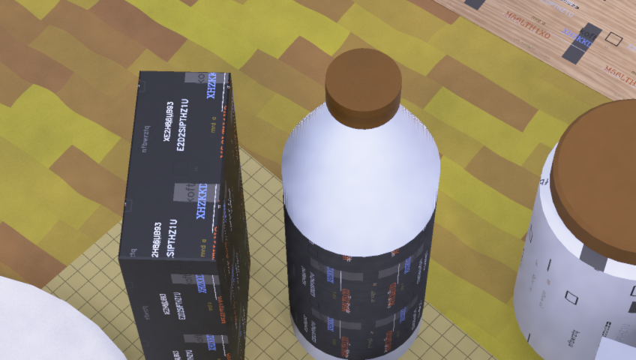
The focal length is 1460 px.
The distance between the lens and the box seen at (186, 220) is 579 mm.
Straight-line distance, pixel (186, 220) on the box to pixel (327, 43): 282 mm.
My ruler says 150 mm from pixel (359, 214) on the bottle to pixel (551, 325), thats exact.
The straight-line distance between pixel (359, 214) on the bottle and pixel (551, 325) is 150 mm.
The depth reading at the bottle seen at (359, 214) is 622 mm.
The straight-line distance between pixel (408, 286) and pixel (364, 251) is 57 mm.
